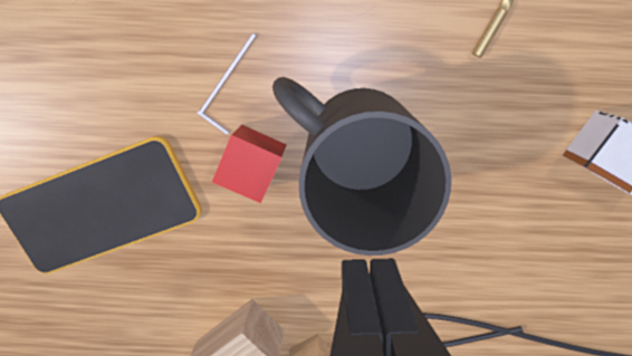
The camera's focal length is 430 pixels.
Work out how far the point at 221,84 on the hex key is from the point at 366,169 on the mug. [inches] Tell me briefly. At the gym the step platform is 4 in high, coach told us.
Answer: approx 5 in
